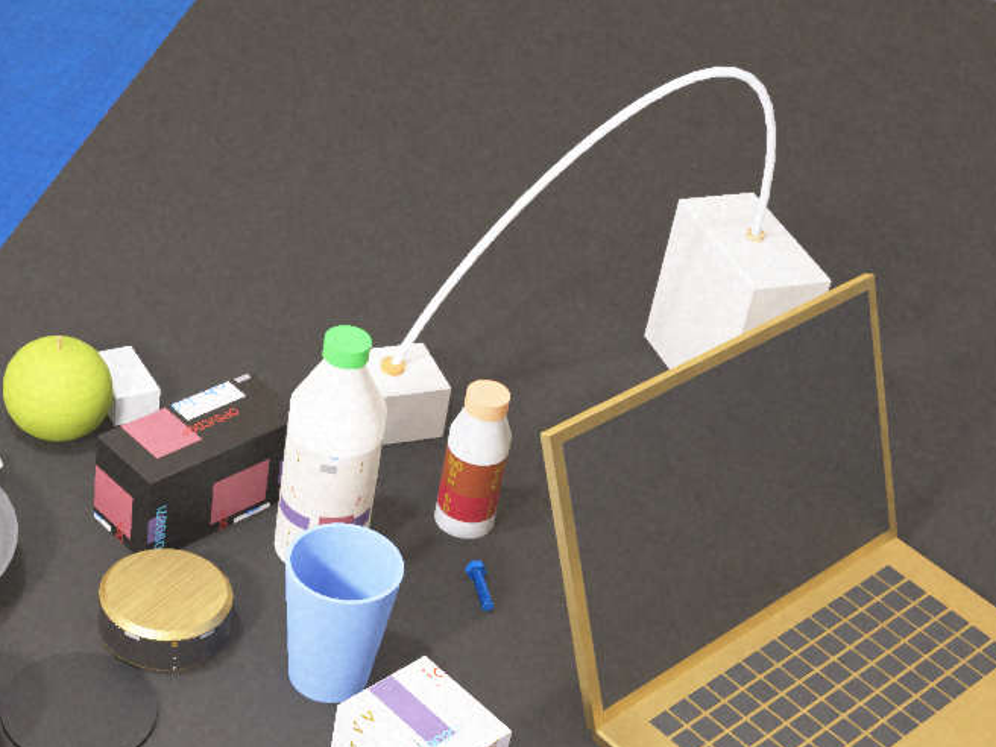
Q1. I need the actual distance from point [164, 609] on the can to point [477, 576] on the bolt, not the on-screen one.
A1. 0.23 m

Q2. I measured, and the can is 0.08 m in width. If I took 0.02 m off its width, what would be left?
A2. 0.06 m

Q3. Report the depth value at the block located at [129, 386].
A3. 1.38 m

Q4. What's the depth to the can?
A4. 1.21 m

